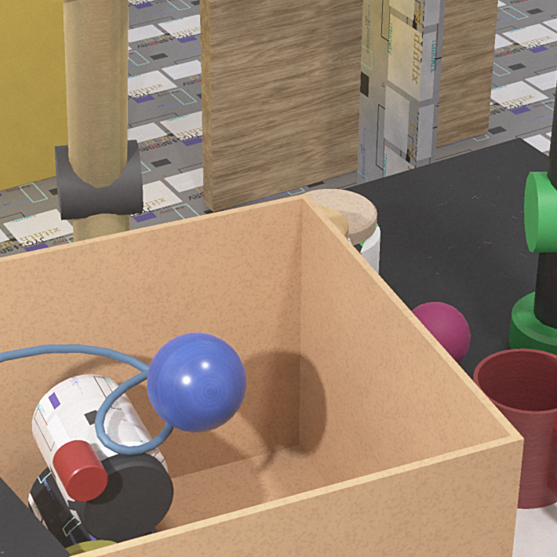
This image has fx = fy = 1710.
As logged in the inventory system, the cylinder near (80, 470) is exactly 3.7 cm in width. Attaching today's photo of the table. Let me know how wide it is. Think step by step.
True size ≈ 3.7 cm (given)
So the width is 3.7 cm.
